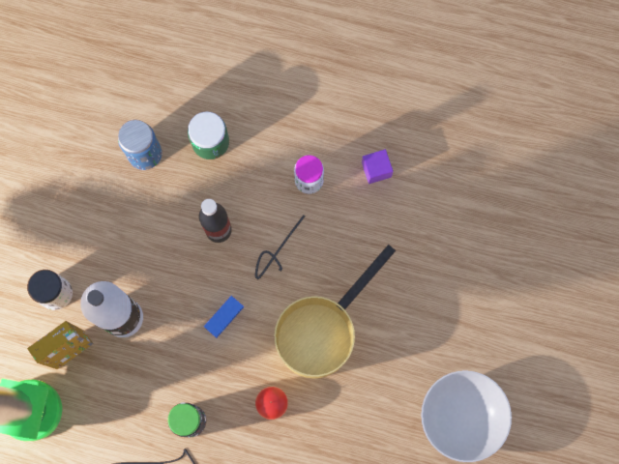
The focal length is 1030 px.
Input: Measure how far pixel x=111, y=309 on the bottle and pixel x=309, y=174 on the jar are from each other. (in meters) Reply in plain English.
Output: A straight line from pixel x=111, y=309 on the bottle to pixel x=309, y=174 on the jar would be 0.52 m long.
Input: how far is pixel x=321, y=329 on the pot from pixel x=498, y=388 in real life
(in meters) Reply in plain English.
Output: The vector from pixel x=321, y=329 on the pot to pixel x=498, y=388 has a length of 0.4 m.
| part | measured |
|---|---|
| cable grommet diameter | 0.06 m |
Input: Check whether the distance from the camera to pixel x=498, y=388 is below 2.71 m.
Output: Yes
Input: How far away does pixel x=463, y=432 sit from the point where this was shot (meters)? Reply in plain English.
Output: Pixel x=463, y=432 sits 2.22 m from the camera.
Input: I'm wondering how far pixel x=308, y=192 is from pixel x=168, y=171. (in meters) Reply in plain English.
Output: The segment joining pixel x=168, y=171 and pixel x=308, y=192 has a length of 0.32 m.
